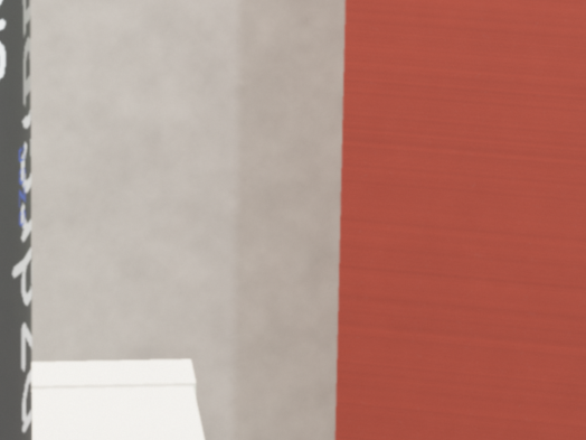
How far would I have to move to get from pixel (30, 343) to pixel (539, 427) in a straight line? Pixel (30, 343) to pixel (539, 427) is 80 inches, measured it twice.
80 inches
